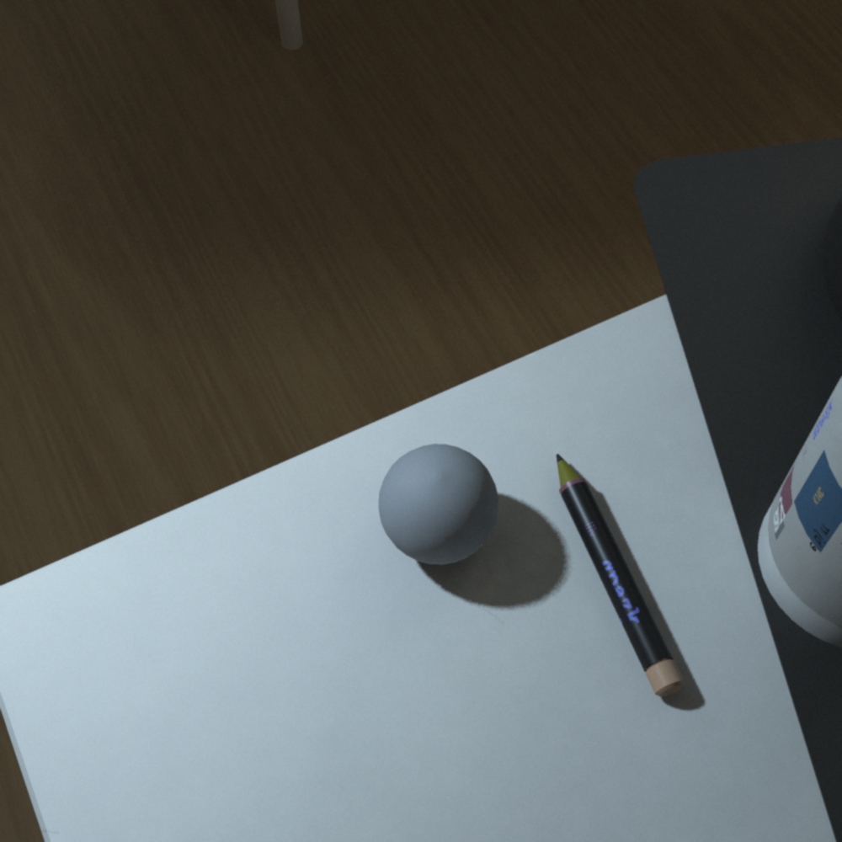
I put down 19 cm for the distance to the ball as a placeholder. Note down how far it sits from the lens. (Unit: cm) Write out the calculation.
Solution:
True span: about 3.9 cm
Edges: (378, 503), (498, 503)
Span in the image = 498 - 378 = 120 px
Focal length: about 1200 px
Distance = focal length * true span / span in the image = 1200 * 3.9 / 120 = 39.0 cm
